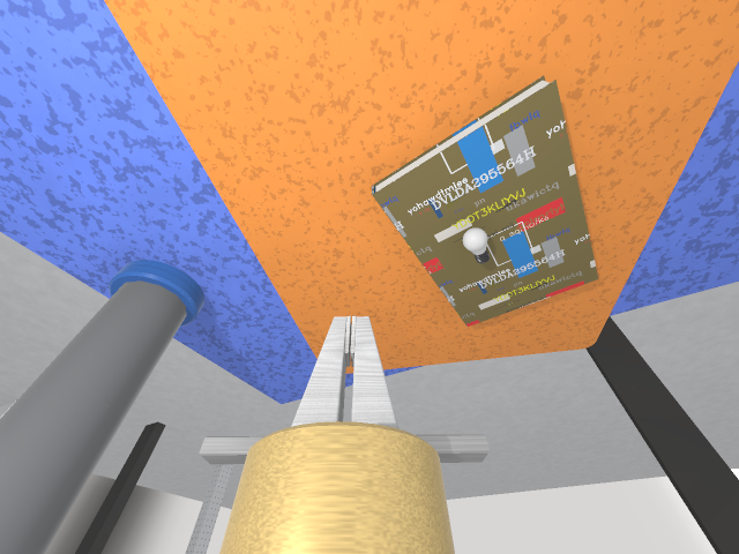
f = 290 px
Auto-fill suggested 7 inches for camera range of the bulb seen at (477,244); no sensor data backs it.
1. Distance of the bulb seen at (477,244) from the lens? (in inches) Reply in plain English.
Approximately 9.7 inches.
